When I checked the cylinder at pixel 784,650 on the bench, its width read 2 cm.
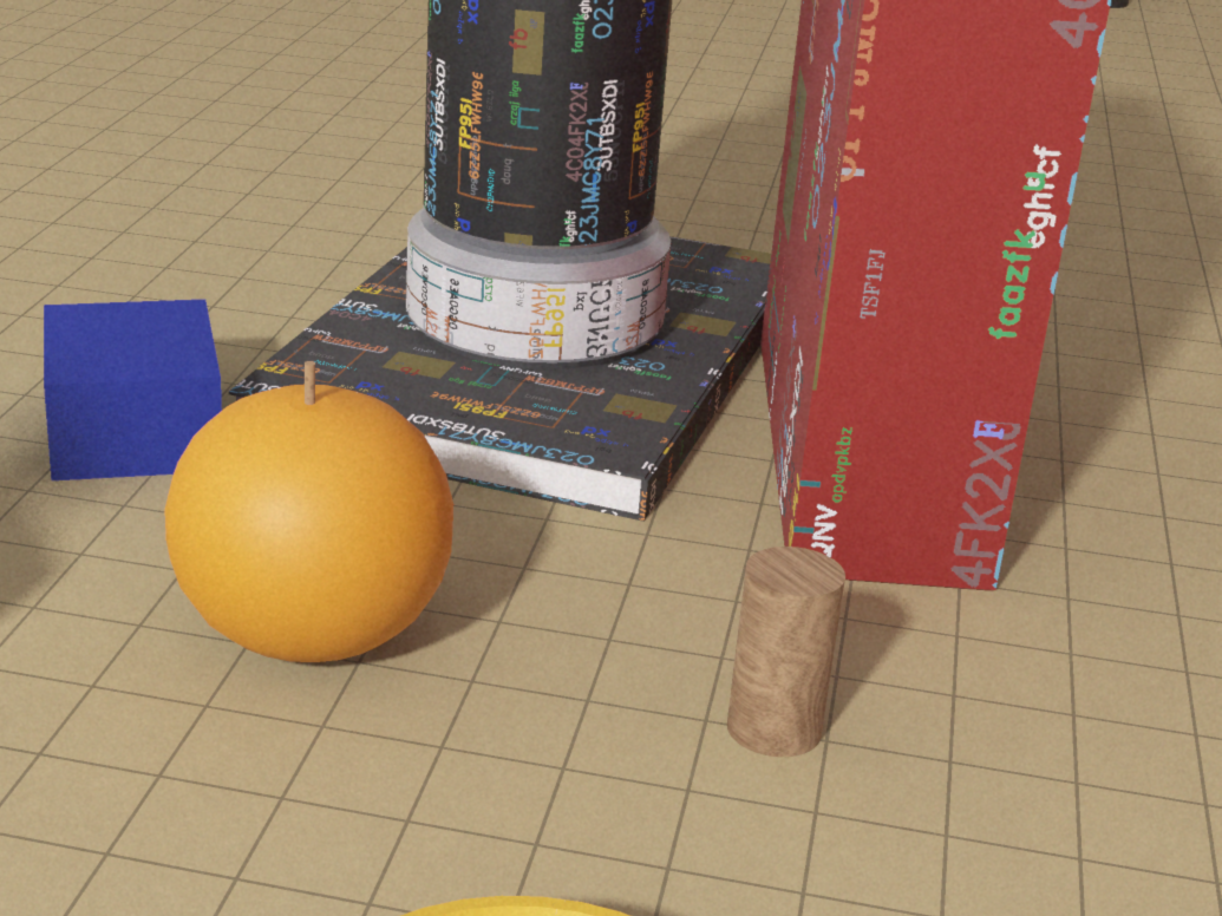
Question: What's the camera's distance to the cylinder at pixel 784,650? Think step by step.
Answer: Real size = 2.0 cm (as stated)
Edges: (737, 645), (833, 658)
Apparent size = sqrt((833 - 737)^2 + (658 - 645)^2) = 97 px
Focal length: about 1910 px
Distance = focal length * real size / apparent size = 1910 * 2.0 / 97 = 39.4 cm
